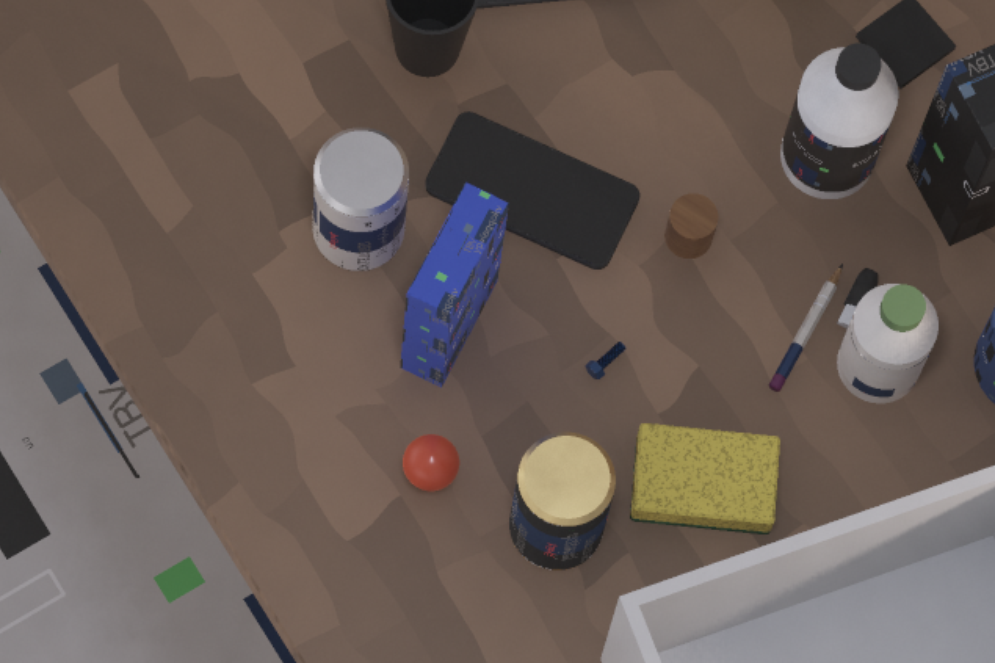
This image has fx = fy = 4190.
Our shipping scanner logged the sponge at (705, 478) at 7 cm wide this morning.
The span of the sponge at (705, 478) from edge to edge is 7 cm.
